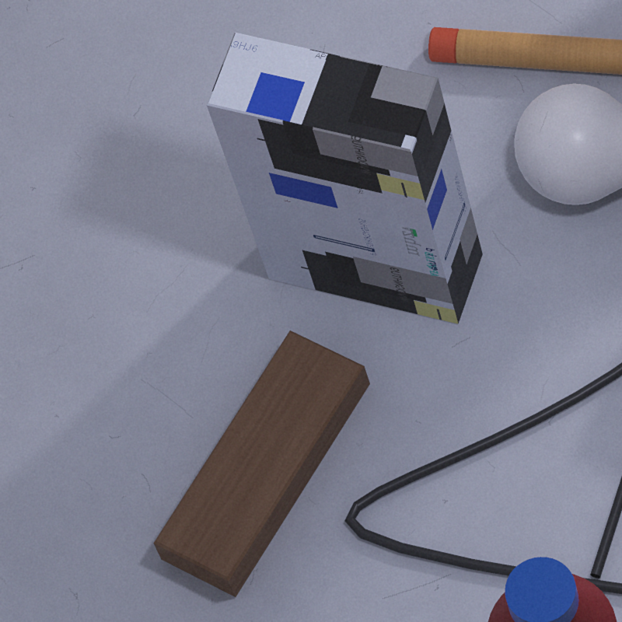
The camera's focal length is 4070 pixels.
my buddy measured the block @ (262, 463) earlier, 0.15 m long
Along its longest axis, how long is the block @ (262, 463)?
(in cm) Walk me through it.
Physical size ≈ 15.0 cm, as given
There's nothing to calculate: the length is 15.0 cm.
